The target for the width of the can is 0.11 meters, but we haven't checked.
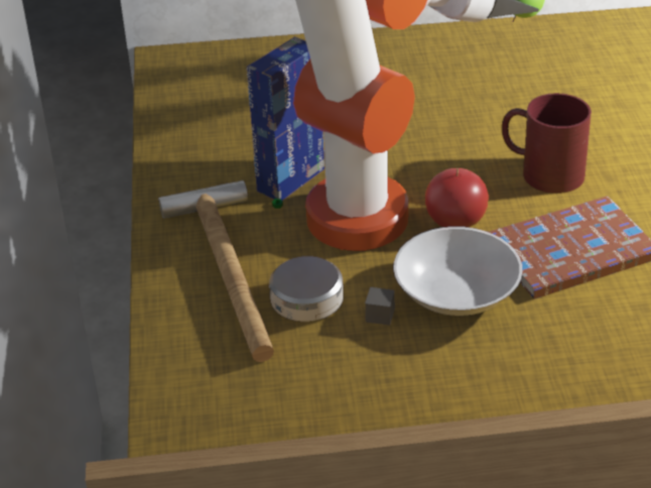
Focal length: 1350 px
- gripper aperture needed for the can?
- That'd be about 0.08 meters.
